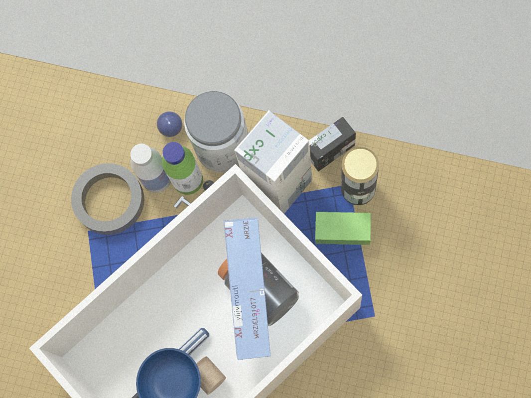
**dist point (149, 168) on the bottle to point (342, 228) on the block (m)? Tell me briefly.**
Just about 0.3 m.

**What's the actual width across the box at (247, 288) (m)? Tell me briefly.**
Somewhere near 0.05 m.

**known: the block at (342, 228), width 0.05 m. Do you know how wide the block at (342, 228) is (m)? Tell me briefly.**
0.05 m

